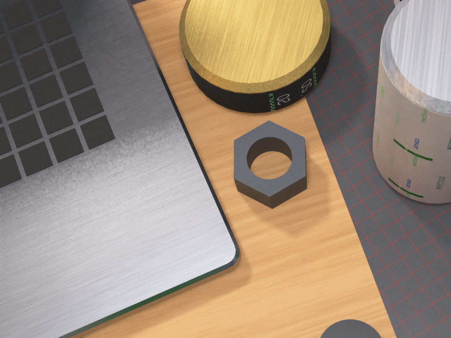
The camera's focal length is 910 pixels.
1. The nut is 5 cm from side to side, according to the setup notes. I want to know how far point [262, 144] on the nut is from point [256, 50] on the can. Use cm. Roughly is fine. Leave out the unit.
7
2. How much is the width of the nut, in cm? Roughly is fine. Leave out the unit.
5
